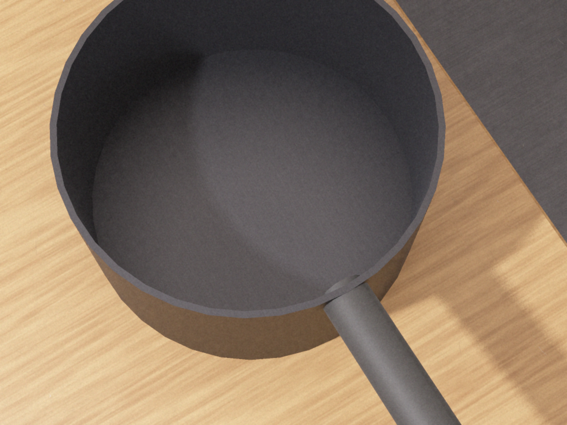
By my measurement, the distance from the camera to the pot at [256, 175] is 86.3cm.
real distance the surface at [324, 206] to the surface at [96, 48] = 18.6cm
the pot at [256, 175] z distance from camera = 86.3cm
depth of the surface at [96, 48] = 78cm
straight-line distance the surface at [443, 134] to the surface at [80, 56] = 21.9cm
